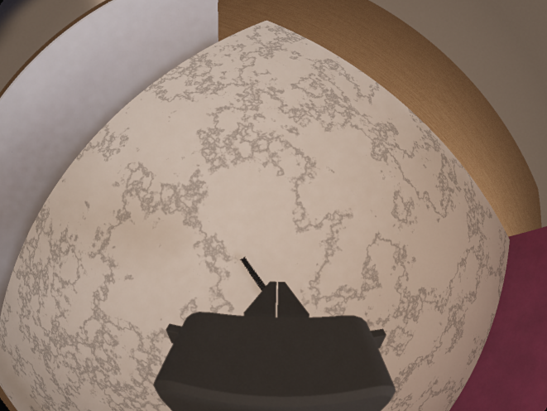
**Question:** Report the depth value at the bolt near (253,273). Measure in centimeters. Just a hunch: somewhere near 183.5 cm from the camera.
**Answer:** 21.9

